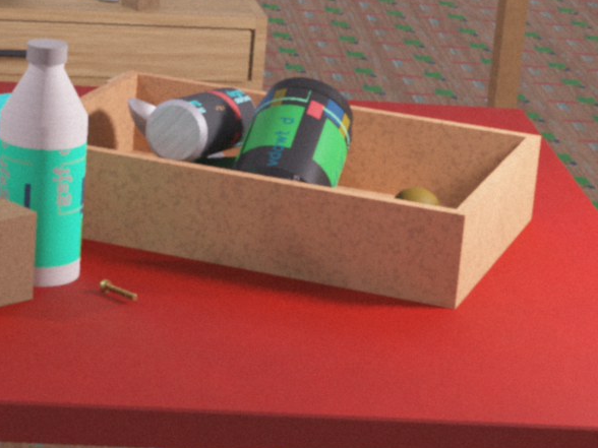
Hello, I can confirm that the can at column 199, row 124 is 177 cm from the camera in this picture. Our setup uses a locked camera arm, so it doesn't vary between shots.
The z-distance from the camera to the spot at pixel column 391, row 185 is 194 cm.
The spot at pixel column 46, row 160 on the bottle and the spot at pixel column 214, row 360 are 21 cm apart.
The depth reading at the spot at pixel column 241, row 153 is 176 cm.
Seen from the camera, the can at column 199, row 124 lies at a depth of 177 cm.
